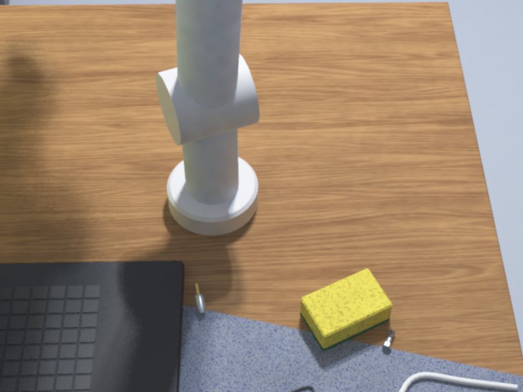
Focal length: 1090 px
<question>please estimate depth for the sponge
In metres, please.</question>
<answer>1.22m.</answer>
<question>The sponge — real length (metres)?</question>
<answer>Roughly 0.09m.</answer>
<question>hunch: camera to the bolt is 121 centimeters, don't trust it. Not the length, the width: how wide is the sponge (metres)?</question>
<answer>About 0.07m.</answer>
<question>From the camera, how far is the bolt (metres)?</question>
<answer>Around 1.23m.</answer>
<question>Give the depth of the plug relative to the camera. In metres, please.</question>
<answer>Close to 1.24m.</answer>
